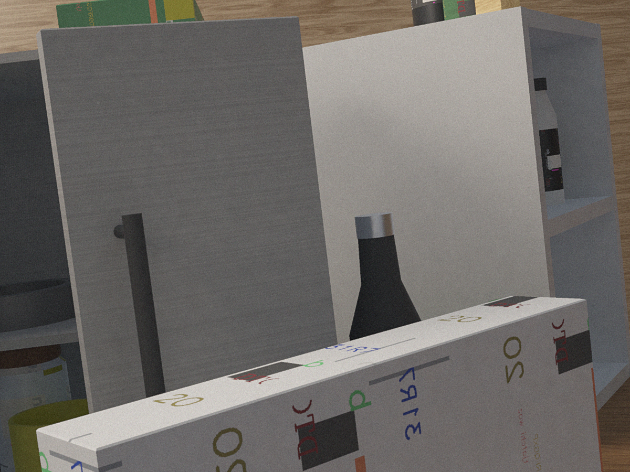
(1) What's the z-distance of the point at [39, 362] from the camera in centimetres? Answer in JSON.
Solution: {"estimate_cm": 77.9}
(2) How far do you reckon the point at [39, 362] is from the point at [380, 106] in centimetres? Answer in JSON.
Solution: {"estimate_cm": 38.3}
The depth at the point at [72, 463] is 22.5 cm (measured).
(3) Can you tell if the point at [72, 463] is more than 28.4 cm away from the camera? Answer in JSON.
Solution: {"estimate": false}
